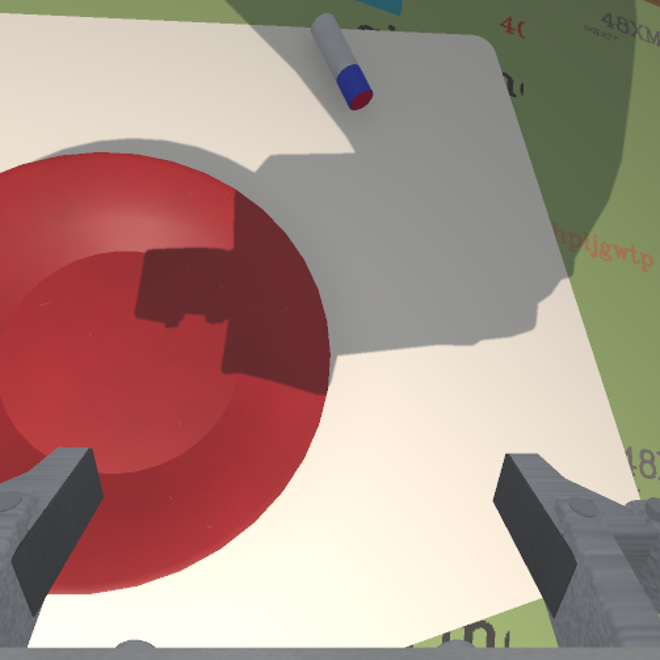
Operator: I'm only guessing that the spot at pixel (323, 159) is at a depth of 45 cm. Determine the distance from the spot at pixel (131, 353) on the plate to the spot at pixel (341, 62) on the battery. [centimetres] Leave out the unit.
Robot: 18.1
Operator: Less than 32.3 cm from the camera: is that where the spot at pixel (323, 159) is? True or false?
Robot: true
